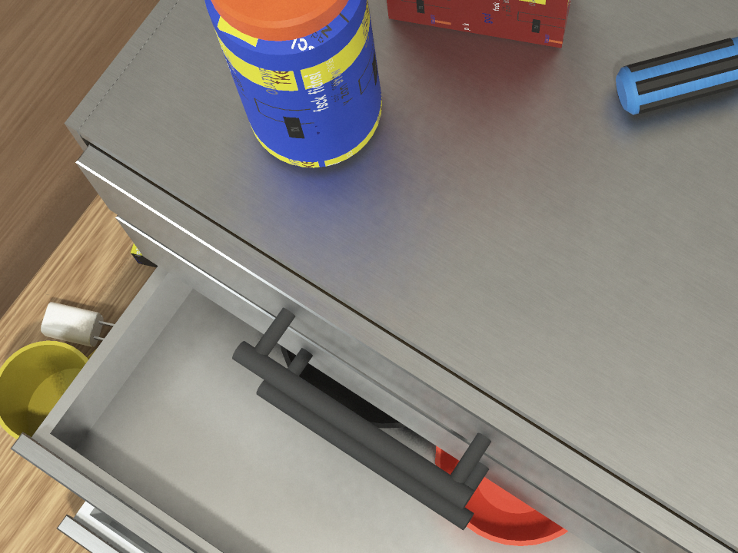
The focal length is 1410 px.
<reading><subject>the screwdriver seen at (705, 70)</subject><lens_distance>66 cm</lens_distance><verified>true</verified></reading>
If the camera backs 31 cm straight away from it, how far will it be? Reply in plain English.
Going by the figure you gave, it's 97 cm.

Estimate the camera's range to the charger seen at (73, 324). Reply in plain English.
The depth is 109.3 cm.

